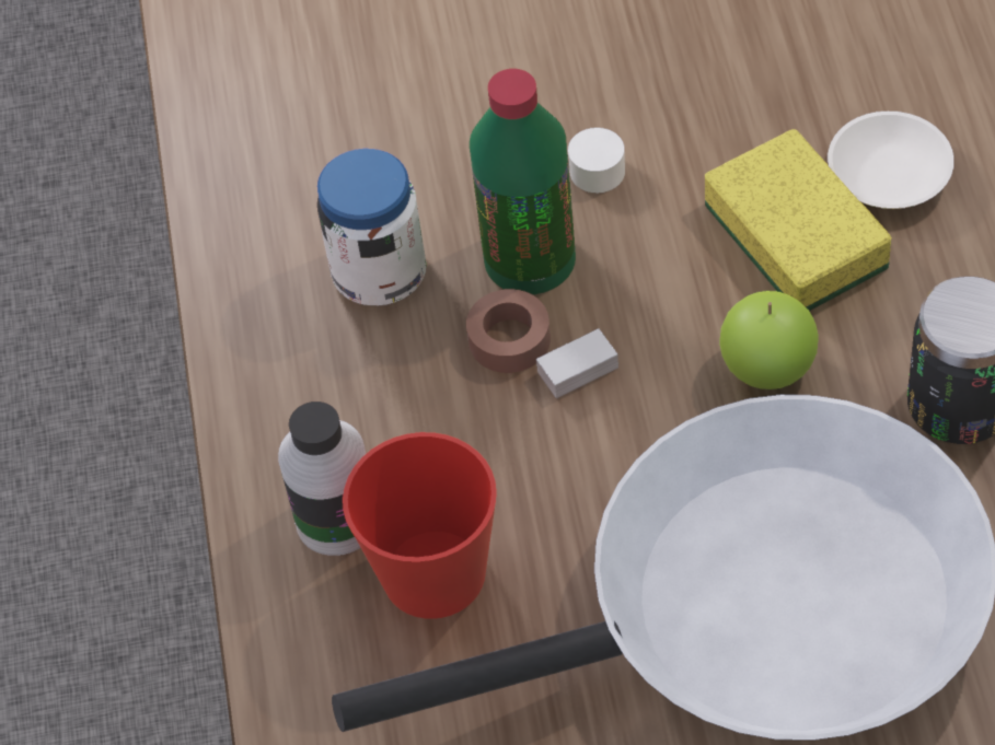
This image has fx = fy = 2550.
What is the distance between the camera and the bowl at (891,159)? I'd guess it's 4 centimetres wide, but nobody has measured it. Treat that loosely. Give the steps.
Real span ~ 7.4 cm
Endpoints: (853, 193), (930, 124)
Span in pixels = sqrt((930 - 853)**2 + (193 - 124)**2) = 103 px
Distance from the camera = focal length * real span / span in pixels = 2550 * 7.4 / 103 = 183.2 cm
